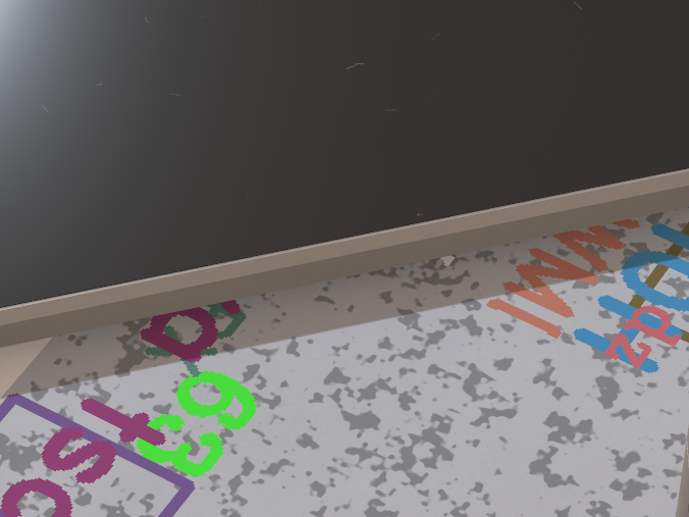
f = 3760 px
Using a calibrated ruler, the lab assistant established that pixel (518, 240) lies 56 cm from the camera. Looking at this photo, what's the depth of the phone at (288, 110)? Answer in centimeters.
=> 57 cm
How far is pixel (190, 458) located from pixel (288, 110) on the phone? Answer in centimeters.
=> 6 cm
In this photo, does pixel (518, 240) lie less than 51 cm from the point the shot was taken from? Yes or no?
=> no
